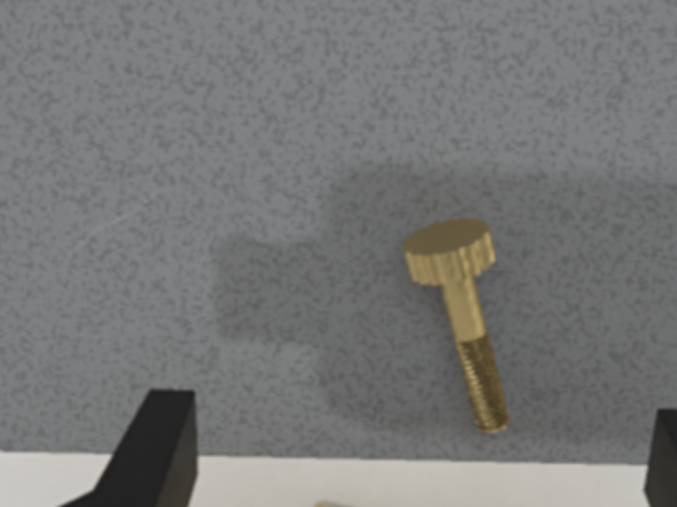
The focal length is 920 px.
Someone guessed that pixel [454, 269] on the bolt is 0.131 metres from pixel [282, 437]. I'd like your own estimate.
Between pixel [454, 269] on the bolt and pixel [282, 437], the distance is 0.069 metres.
